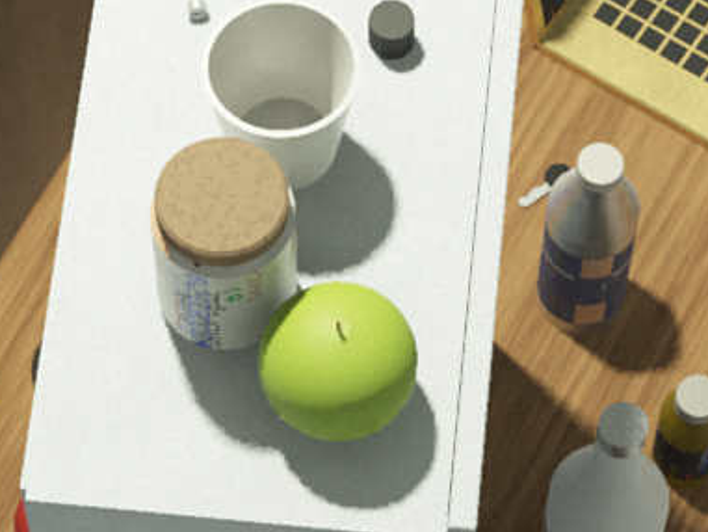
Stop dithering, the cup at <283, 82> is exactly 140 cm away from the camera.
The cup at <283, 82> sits 140 cm from the camera.
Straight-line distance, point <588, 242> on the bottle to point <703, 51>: 21 cm.
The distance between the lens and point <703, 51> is 194 cm.
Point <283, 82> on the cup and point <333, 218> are 6 cm apart.
